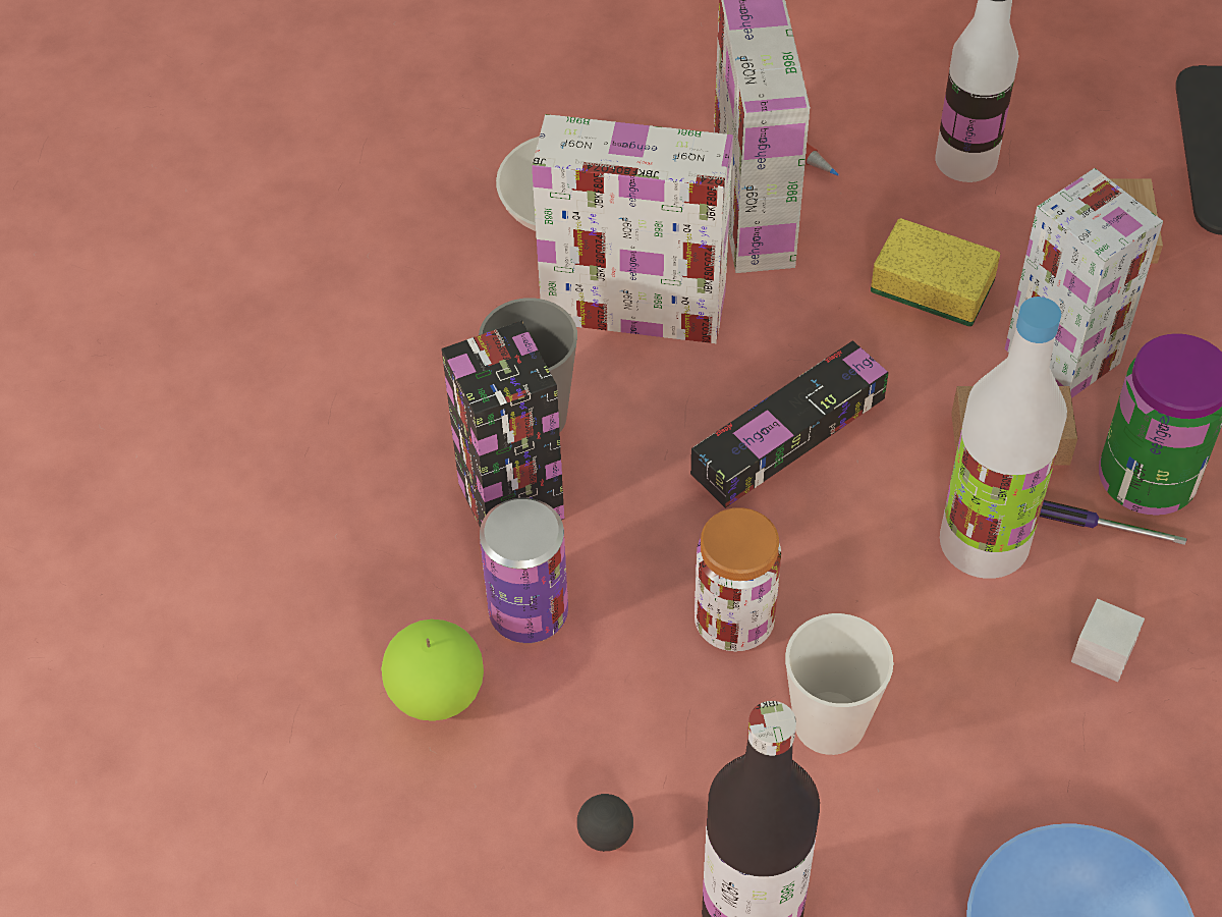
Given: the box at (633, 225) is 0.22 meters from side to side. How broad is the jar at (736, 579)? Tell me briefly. 0.09 meters
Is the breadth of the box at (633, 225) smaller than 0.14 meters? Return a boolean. False
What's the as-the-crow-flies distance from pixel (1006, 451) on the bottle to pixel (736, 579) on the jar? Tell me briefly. 0.3 meters
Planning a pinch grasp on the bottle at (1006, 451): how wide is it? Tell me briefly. 0.1 meters
